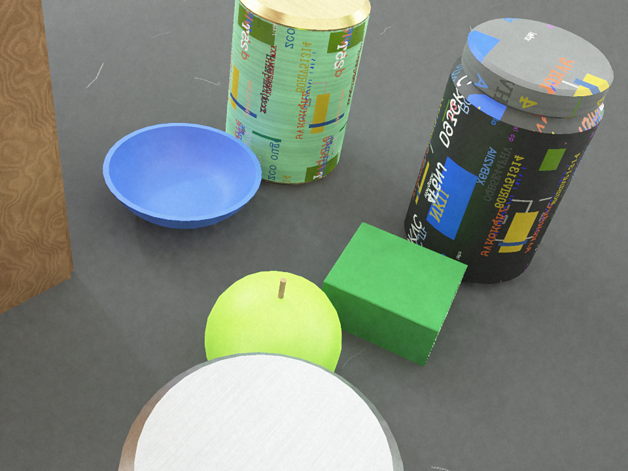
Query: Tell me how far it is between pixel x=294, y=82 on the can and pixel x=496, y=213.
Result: about 5 inches
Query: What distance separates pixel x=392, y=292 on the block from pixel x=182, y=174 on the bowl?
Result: about 6.1 inches
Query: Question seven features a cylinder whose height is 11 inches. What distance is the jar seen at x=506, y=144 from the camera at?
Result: about 13.1 inches
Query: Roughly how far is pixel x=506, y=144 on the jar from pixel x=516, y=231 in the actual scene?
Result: about 2.2 inches
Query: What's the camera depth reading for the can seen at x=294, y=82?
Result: about 15.2 inches
